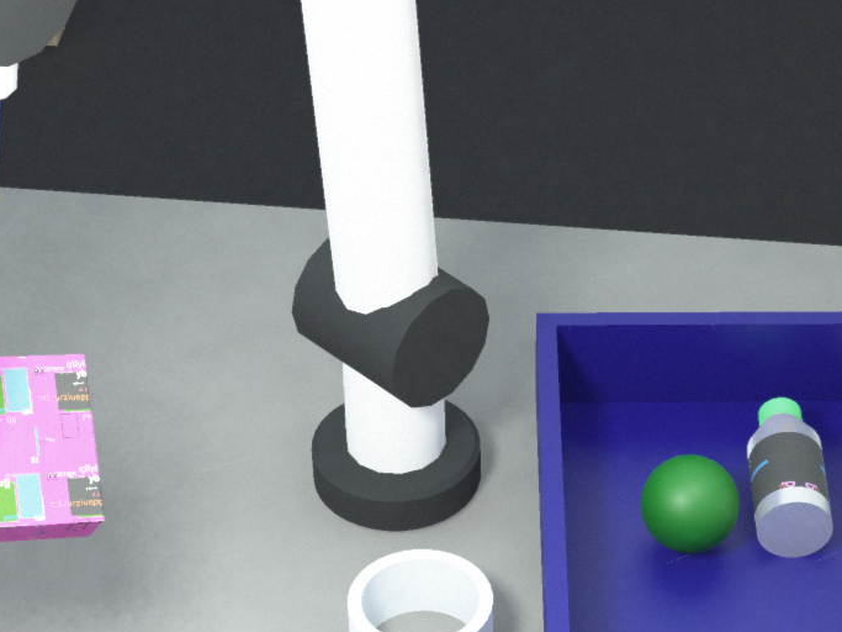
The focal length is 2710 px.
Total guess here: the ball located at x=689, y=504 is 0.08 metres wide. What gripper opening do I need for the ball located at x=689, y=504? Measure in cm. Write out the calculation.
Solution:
Distance ≈ 181.0 cm
Edge pixels: (655, 469), (724, 538)
Size in the image = √((724 - 655)² + (538 - 469)²) = 98 px
True size = distance × size in the image / focal length = 181.0 × 98 / 2710 = 6.5 cm
